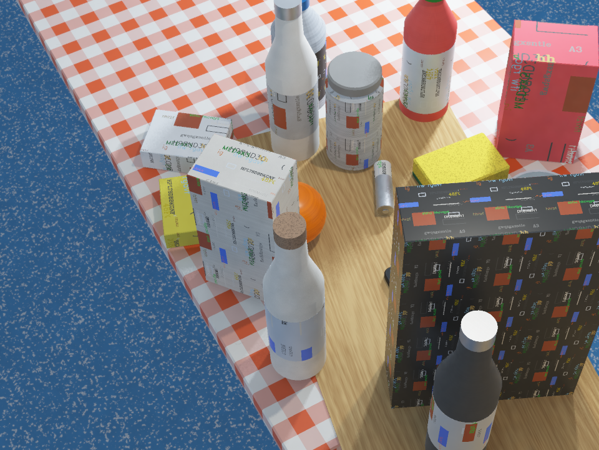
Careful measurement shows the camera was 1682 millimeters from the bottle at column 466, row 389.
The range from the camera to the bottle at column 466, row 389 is 1682 millimeters.
